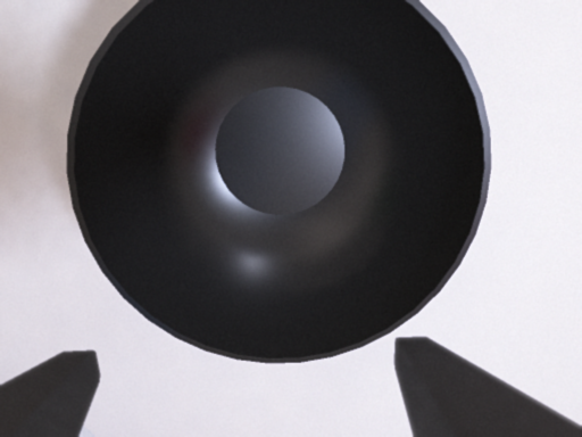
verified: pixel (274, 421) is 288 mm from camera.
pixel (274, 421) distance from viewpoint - 288 mm
